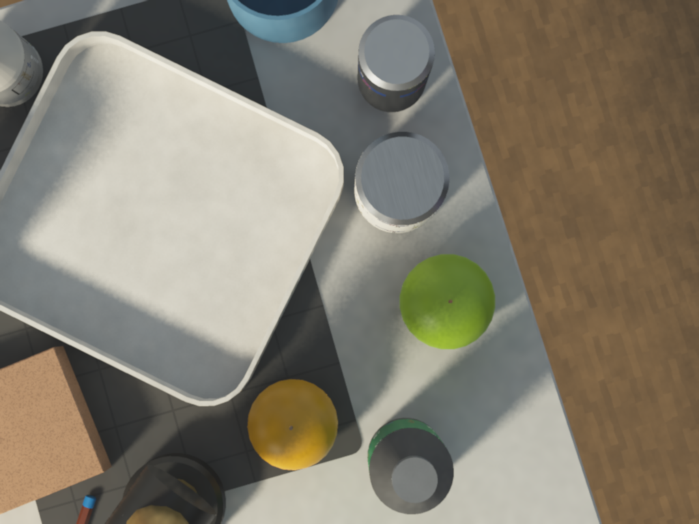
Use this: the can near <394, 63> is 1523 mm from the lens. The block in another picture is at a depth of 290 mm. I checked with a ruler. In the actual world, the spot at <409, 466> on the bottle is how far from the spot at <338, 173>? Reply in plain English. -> As the crow flies, the spot at <409, 466> on the bottle to the spot at <338, 173> is 371 mm.
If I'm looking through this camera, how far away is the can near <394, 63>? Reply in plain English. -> Seen from the camera, the can near <394, 63> lies at a depth of 1523 mm.
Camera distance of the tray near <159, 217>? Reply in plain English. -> The distance between the lens and the tray near <159, 217> is 1694 mm.
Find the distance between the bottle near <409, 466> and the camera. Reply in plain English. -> The distance between the lens and the bottle near <409, 466> is 1454 mm.
